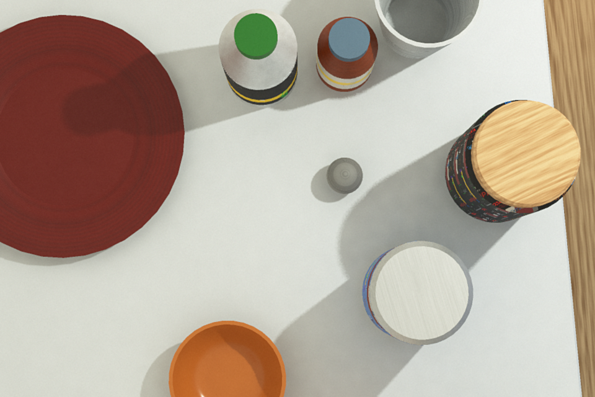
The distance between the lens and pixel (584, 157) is 1825 millimeters.
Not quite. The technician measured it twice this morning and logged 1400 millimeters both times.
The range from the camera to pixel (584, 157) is 1400 millimeters.
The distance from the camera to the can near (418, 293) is 668 millimeters.
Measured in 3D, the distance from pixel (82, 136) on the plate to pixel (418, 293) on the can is 235 millimeters.
